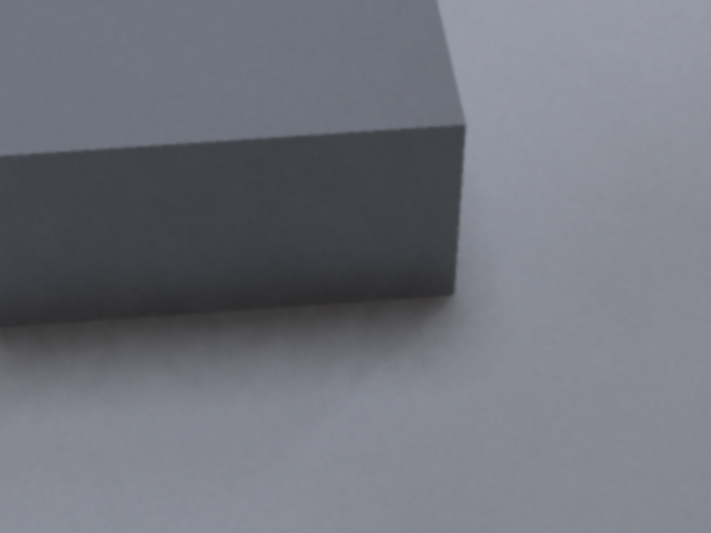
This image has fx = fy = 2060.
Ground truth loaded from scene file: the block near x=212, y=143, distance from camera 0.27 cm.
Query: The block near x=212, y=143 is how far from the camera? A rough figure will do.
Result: That 0.27 cm doesn't fit this picture. I'd estimate 24 cm.
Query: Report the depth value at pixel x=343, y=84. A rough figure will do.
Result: Around 25 cm
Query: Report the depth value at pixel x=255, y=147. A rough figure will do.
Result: Around 24 cm
